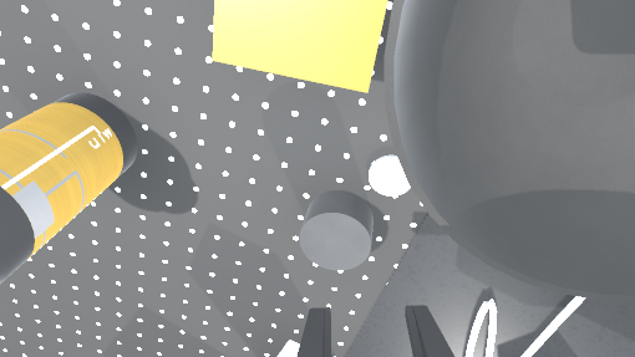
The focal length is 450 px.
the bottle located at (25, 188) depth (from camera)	183 mm
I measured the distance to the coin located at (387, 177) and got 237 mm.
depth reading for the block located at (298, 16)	177 mm
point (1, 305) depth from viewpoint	346 mm
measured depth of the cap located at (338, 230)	235 mm
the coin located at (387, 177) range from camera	237 mm
